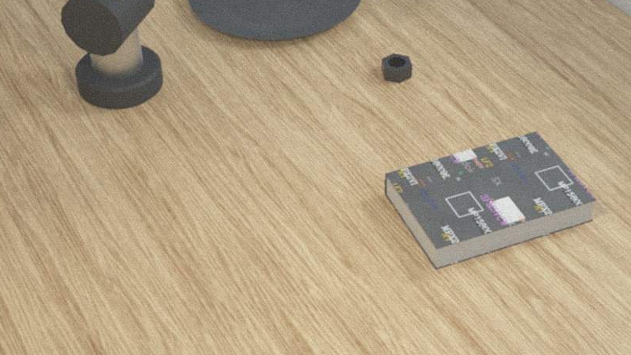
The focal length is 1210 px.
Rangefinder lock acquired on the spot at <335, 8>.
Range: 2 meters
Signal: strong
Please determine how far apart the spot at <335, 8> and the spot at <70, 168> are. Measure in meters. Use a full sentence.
Taking depth into account, the spot at <335, 8> and the spot at <70, 168> are 0.5 meters apart.
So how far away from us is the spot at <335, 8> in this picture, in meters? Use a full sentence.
The spot at <335, 8> is at a depth of 2 meters.
